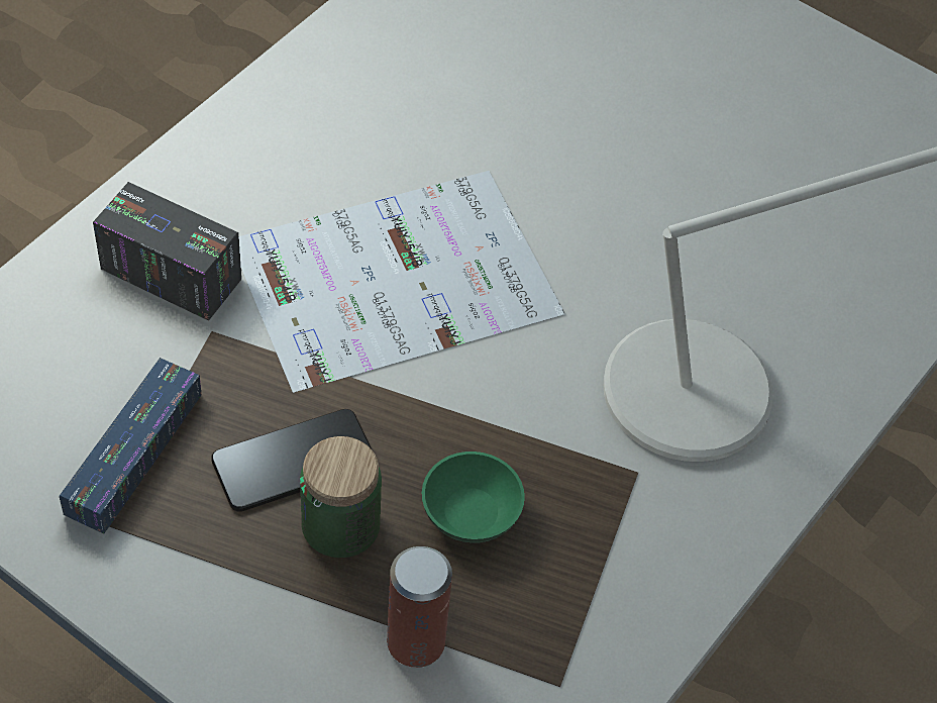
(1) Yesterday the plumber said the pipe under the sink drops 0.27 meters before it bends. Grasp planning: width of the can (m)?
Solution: 0.05
